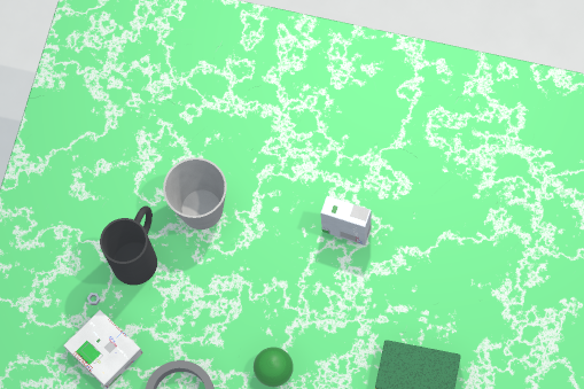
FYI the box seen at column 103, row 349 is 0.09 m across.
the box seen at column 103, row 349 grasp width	0.09 m
